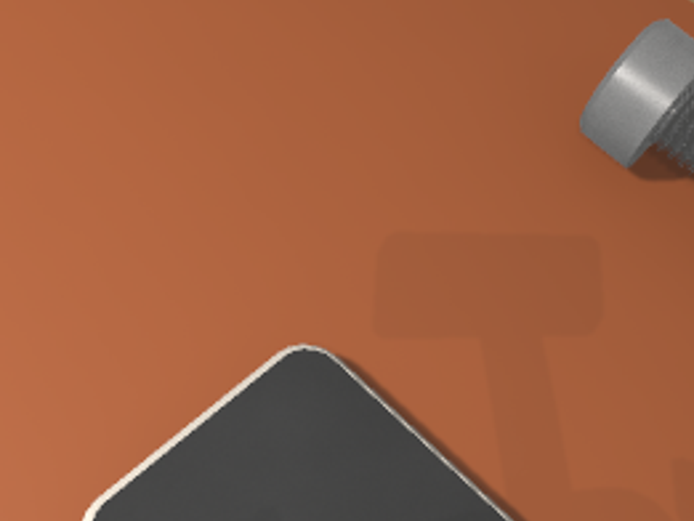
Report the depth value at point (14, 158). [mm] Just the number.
234

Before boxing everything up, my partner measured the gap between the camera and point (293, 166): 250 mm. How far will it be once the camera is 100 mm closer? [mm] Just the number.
150

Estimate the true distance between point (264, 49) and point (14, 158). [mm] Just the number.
77

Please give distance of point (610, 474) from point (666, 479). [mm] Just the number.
15

